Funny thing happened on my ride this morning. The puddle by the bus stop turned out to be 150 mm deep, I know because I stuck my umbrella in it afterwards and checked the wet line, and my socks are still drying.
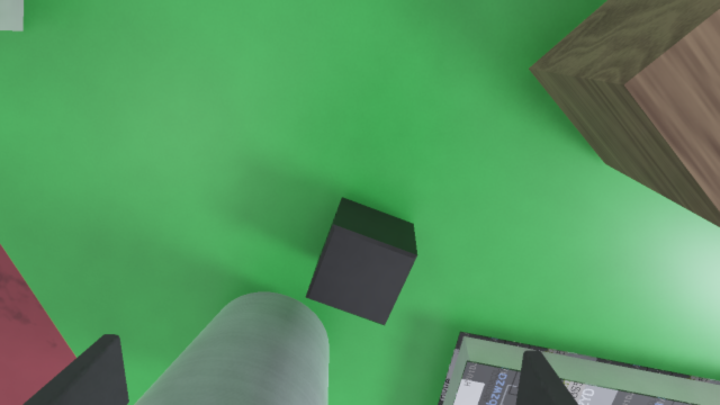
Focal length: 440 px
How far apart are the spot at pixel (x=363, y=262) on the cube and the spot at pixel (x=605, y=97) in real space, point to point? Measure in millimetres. Approx. 85 mm.
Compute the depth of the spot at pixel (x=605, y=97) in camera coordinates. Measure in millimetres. Approx. 106 mm.
